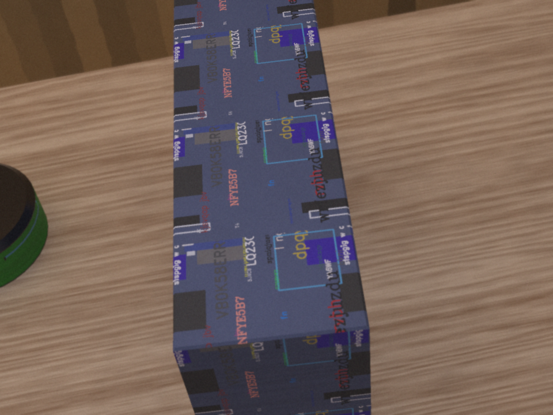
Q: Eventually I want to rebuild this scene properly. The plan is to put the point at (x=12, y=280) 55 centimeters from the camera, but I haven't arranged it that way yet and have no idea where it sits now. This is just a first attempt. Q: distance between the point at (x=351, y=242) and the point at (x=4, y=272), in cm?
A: 31 centimeters
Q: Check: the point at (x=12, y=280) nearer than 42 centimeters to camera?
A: no
